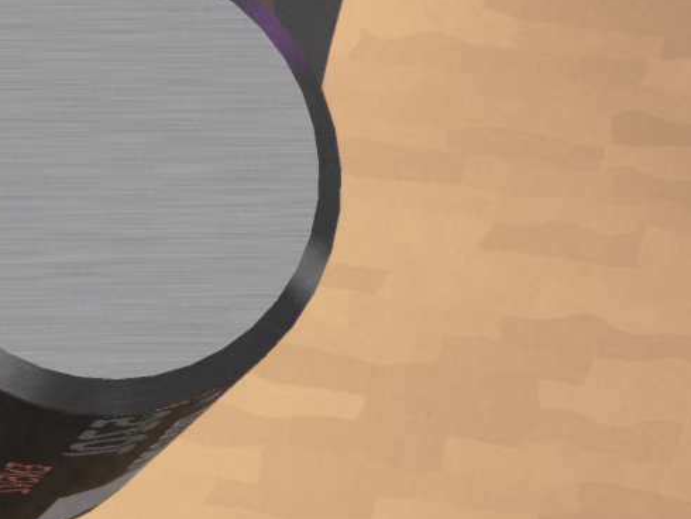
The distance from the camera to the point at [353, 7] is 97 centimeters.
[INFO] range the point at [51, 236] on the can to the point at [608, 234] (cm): 31
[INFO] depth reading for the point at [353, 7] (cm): 97
